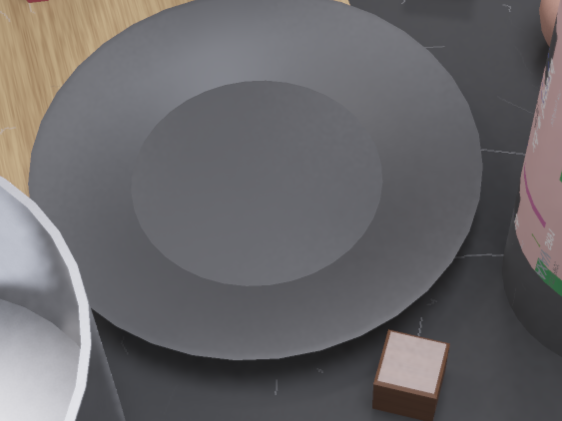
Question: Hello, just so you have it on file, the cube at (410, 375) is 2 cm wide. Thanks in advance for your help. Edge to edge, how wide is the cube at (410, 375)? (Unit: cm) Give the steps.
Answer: Actual size = 2.0 cm (given)
Answer: 2.0 cm
